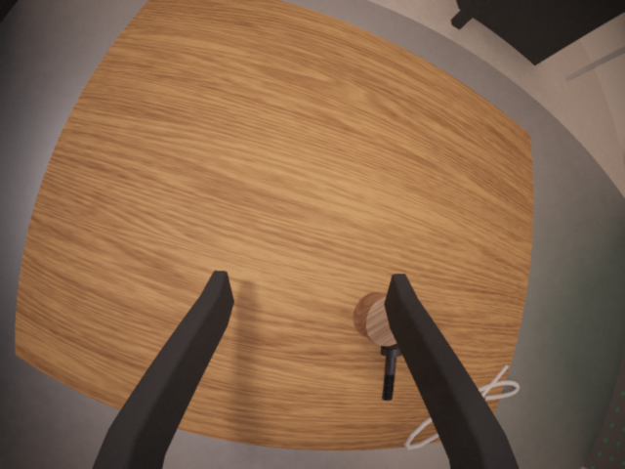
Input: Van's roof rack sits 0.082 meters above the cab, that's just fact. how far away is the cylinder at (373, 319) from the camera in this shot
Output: The camera sees the cylinder at (373, 319) at a depth of 0.157 meters.
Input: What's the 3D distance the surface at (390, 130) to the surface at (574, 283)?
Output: The Euclidean distance from the surface at (390, 130) to the surface at (574, 283) measures 0.348 meters.
